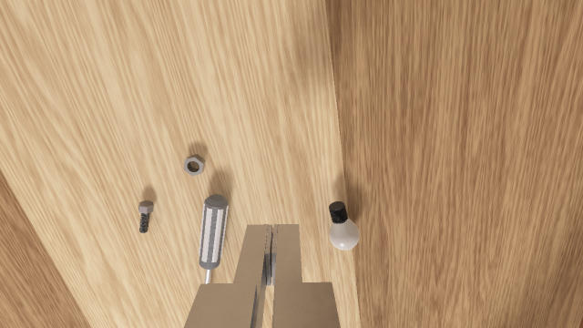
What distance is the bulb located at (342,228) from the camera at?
It's roughly 212 mm from the lens.

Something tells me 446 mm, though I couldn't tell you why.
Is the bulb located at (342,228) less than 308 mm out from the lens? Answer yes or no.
Yes

